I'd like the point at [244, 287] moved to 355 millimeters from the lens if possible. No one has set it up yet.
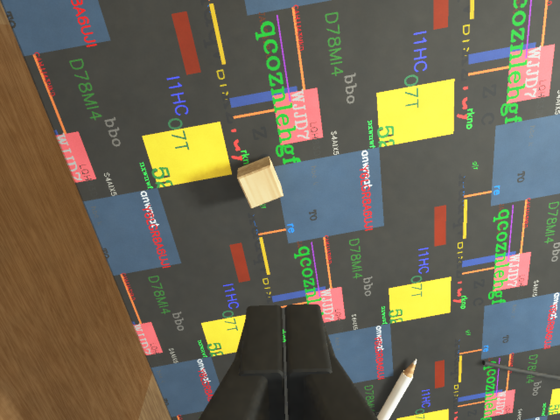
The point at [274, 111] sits 264 millimeters from the camera.
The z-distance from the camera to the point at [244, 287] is 319 millimeters.
